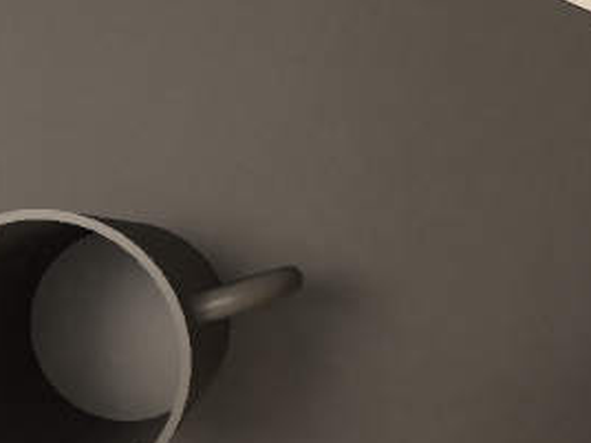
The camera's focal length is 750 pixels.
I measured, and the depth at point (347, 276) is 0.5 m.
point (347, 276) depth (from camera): 0.5 m
